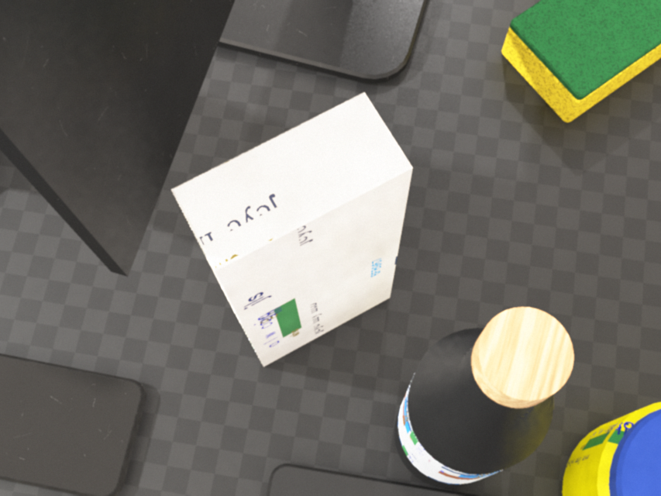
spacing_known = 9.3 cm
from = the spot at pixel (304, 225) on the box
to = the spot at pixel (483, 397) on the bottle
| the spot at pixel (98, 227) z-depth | 32.9 cm |
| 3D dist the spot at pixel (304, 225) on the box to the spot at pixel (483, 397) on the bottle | 9.3 cm |
